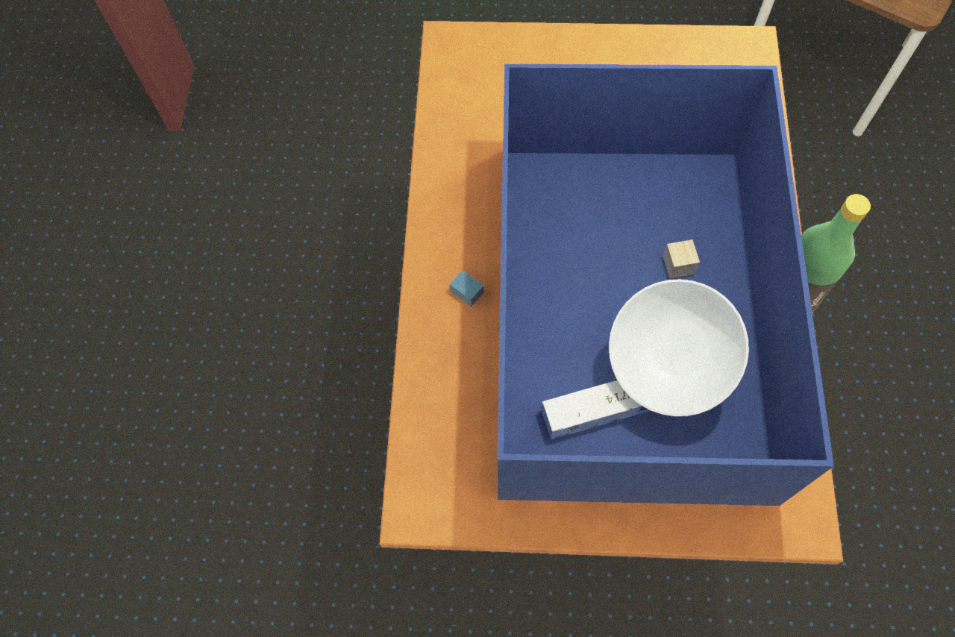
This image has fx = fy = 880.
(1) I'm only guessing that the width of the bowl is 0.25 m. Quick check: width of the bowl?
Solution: 0.19 m
